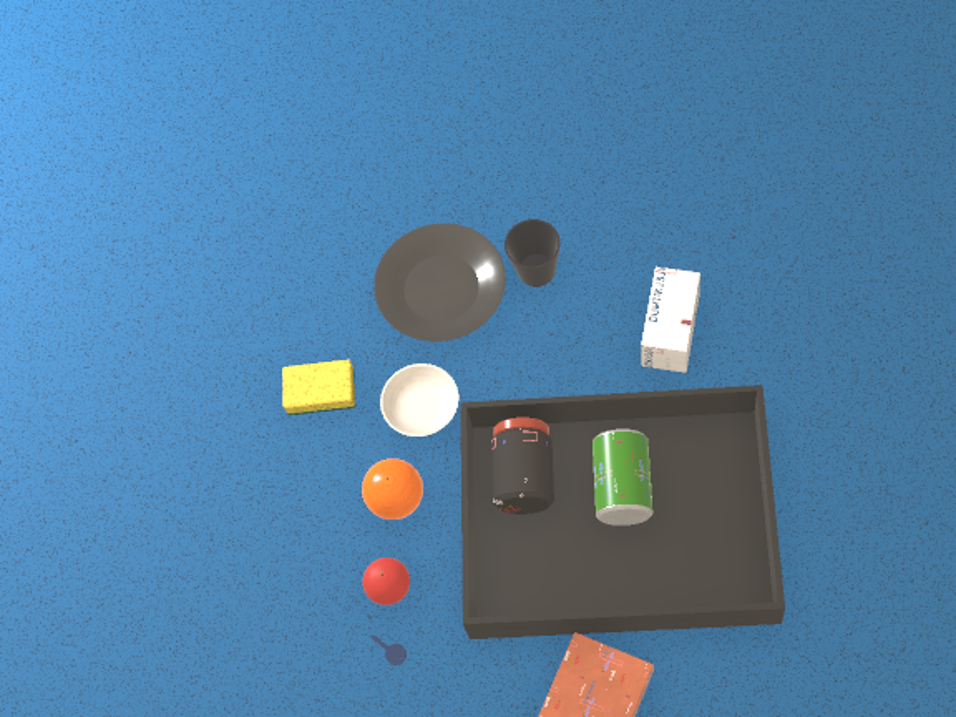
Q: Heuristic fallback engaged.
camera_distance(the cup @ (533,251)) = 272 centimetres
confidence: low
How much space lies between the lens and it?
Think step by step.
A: True span ~ 7.5 cm
Edge pixels: (507, 253), (558, 253)
Apparent span = 558 - 507 = 51 px
Focal length ~ 1590 px
Distance = focal length * true span / apparent span = 1590 * 7.5 / 51 = 233.8 cm
